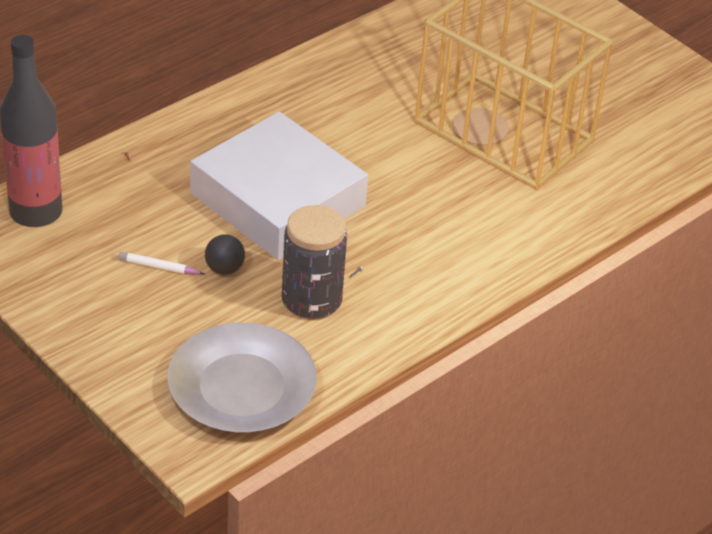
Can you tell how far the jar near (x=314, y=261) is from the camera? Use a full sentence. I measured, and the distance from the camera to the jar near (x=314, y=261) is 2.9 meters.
The camera sees the jar near (x=314, y=261) at a depth of 2.9 meters.

